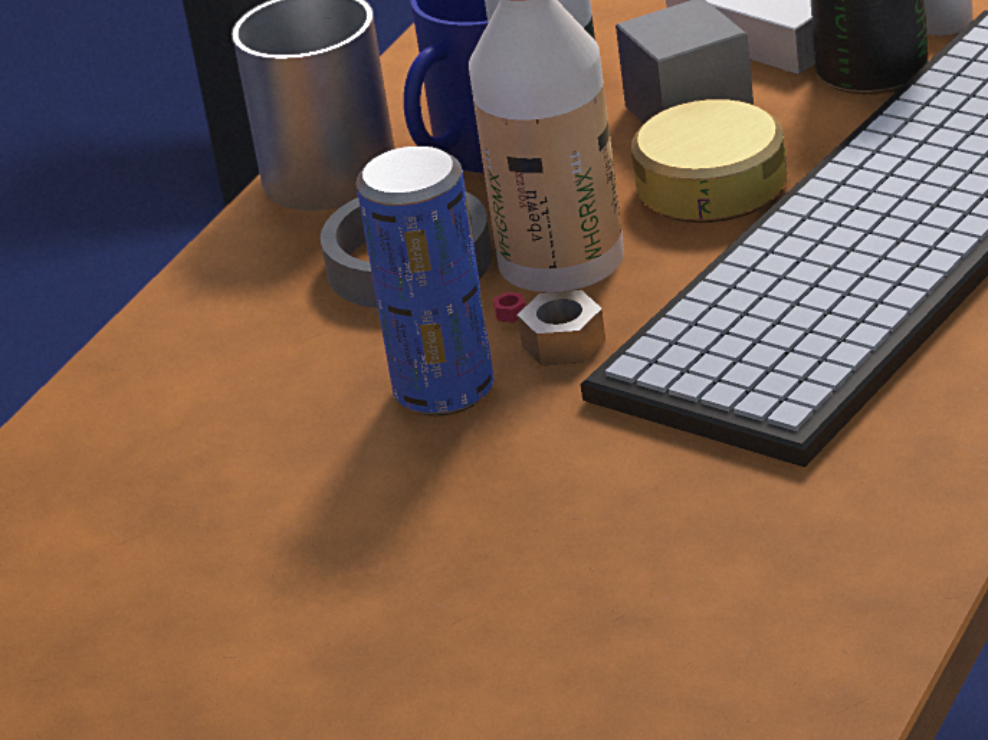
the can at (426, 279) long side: 0.14 m
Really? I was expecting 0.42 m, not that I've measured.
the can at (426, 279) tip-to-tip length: 0.14 m
